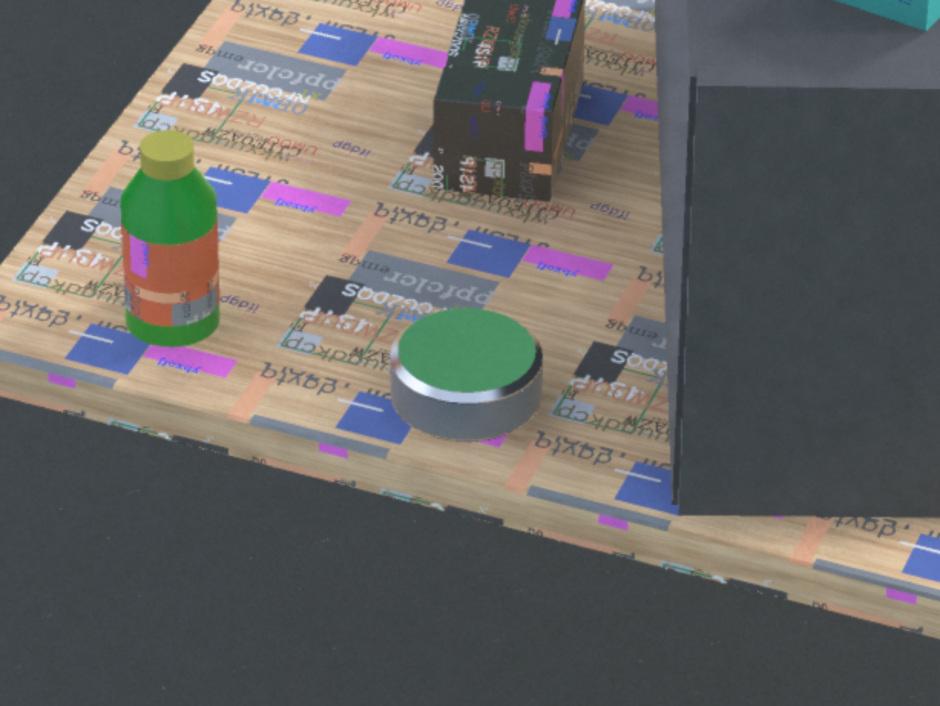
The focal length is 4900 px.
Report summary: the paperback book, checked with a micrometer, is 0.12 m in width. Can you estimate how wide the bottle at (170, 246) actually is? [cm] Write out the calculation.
Depth ~ 274.6 cm
Edges: (121, 240), (216, 237)
Apparent size = sqrt((216 - 121)**2 + (240 - 237)**2) = 95 px
True size = depth * apparent size / focal length = 274.6 * 95 / 4900 = 5.3 cm
